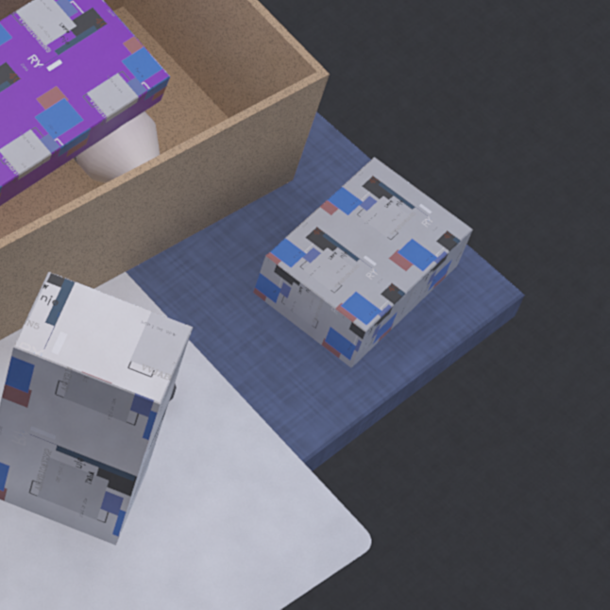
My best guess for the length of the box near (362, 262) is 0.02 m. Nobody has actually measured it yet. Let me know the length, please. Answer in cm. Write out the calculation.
Depth ≈ 204.0 cm
Edge pixels: (295, 324), (427, 196)
Size in the image = √((427 − 295)² + (324 − 196)²) = 184 px
Focal length ≈ 2910 px
Physical size = depth × size in the image / focal length = 204.0 × 184 / 2910 = 12.9 cm
